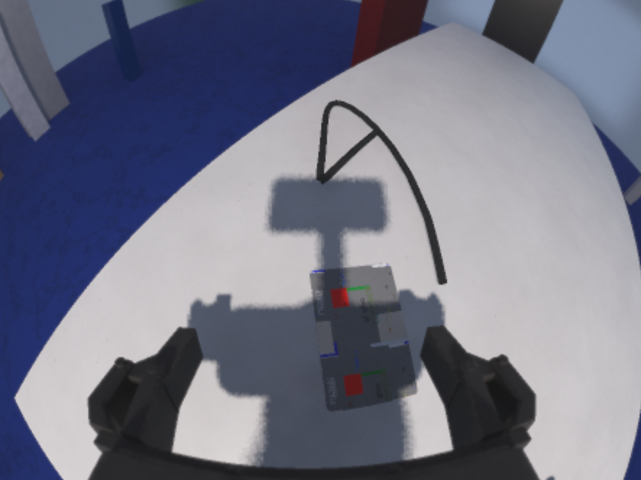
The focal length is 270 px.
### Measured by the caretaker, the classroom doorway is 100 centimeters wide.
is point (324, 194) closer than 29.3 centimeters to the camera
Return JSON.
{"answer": true}

